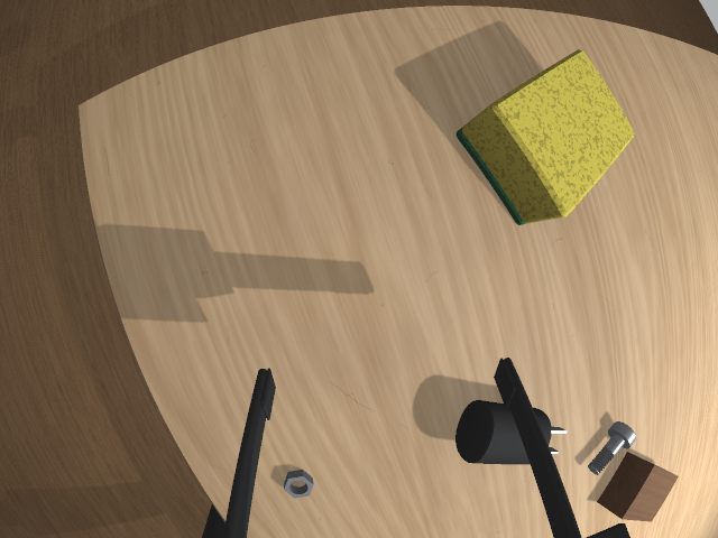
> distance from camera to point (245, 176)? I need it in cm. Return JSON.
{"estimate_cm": 14.4}
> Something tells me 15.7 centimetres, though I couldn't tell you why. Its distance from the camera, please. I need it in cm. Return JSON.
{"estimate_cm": 14.4}
